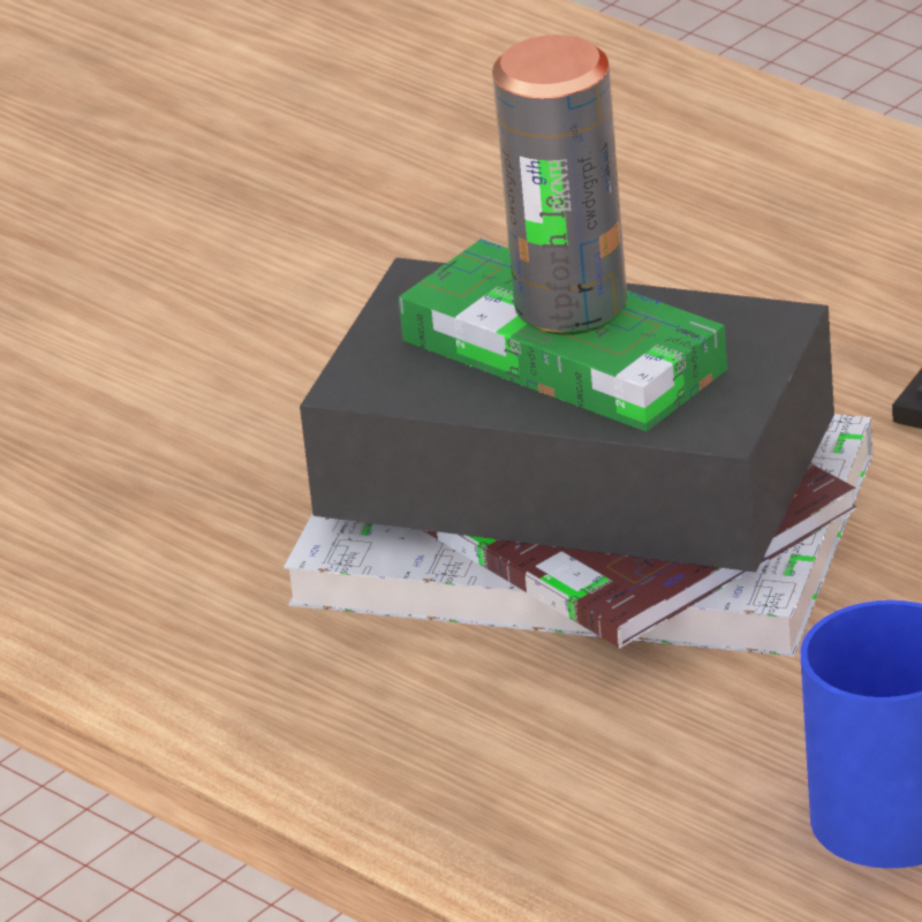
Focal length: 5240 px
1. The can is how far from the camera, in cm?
About 238 centimetres.
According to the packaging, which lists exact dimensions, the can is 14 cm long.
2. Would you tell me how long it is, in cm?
14 centimetres.
